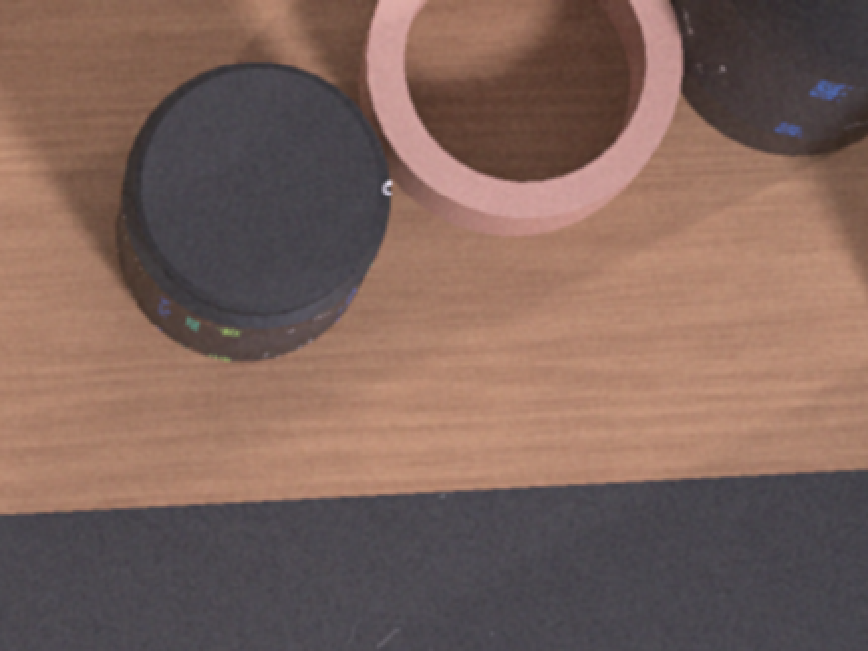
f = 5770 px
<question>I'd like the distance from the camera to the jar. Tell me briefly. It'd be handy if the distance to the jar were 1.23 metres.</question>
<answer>Estimated at 1.72 metres.</answer>
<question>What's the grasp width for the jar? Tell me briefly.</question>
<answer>0.08 metres or so.</answer>
